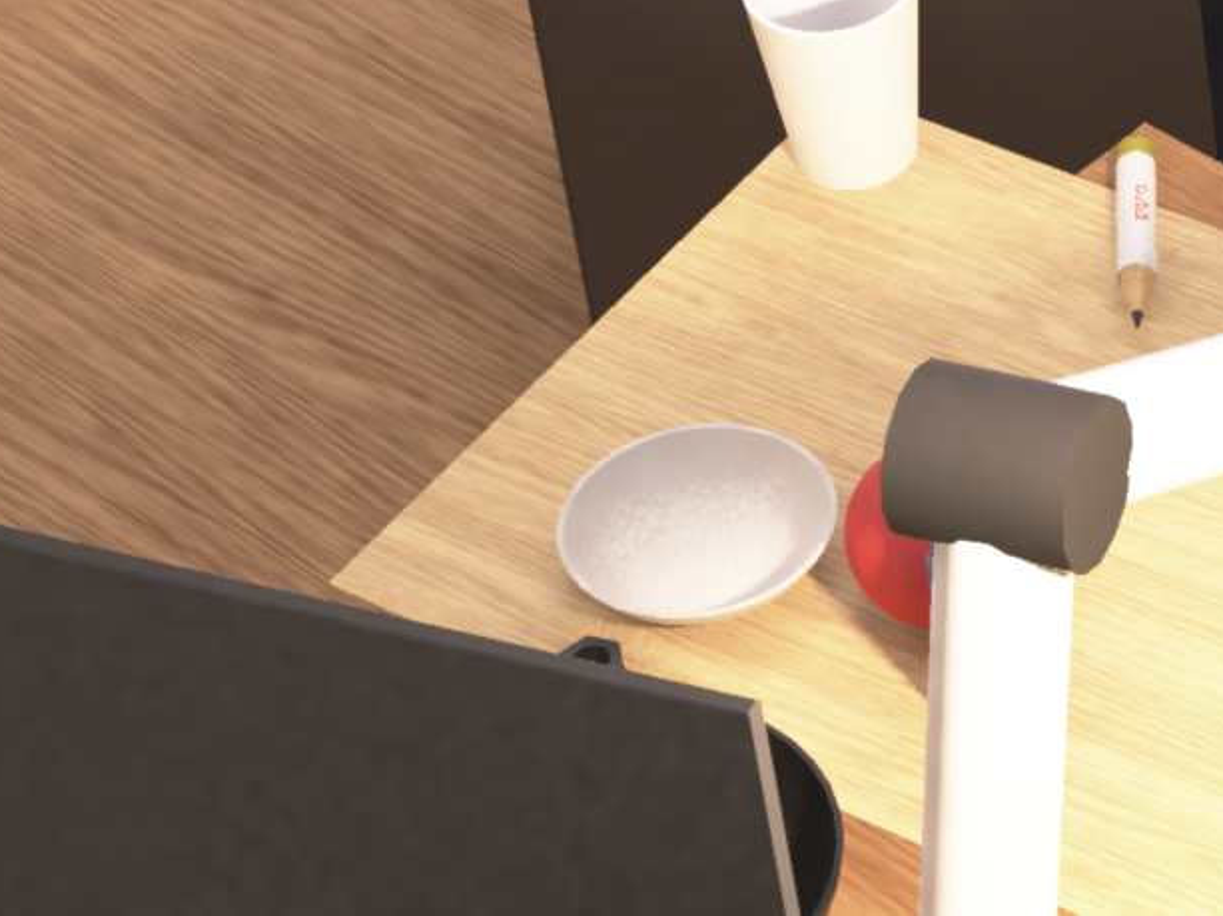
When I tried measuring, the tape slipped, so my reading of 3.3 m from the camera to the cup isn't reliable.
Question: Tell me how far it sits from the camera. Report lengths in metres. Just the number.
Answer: 2.94

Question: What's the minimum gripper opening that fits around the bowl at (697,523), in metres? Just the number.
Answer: 0.12

